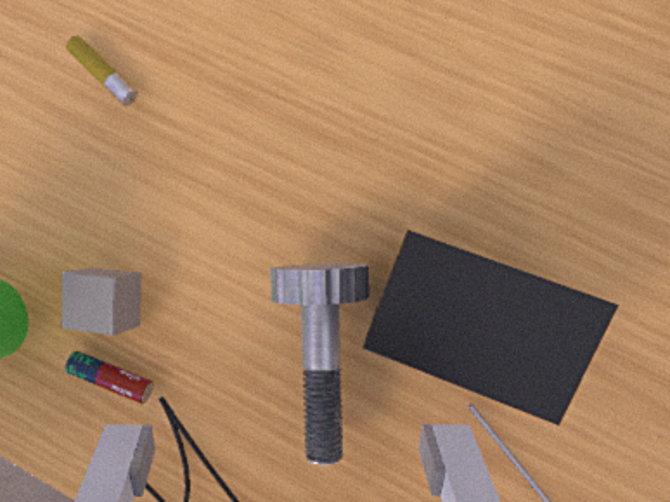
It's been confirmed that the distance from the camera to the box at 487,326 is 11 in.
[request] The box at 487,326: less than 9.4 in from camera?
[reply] no
